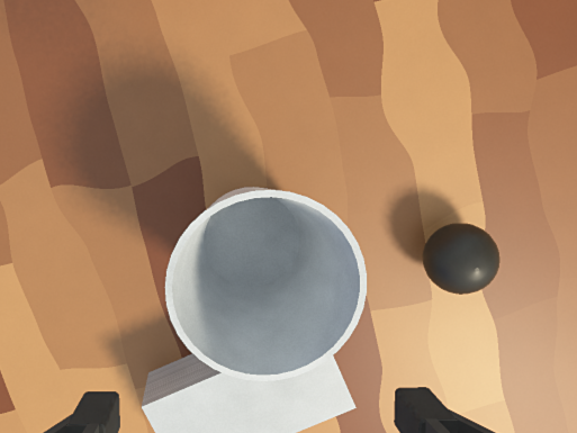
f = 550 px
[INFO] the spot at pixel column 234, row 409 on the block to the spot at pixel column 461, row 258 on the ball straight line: 14.7 cm
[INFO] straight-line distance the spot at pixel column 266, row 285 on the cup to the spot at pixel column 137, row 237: 8 cm
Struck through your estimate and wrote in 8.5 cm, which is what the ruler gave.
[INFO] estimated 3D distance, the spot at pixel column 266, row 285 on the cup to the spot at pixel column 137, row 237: 8.5 cm
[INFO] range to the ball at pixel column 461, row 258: 32.3 cm
